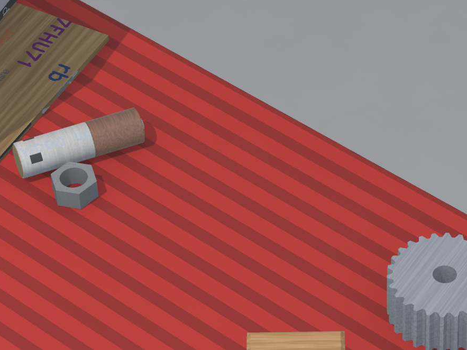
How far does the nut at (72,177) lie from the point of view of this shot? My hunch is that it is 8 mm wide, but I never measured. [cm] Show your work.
Actual size ≈ 1.7 cm
Edge pixels: (52, 188), (96, 182)
Size in pixels = √((96 - 52)² + (188 - 182)²) = 44 px
Focal length ≈ 2460 px
Distance from the camera = focal length · actual size / size in pixels = 2460 · 1.7 / 44 = 95.0 cm
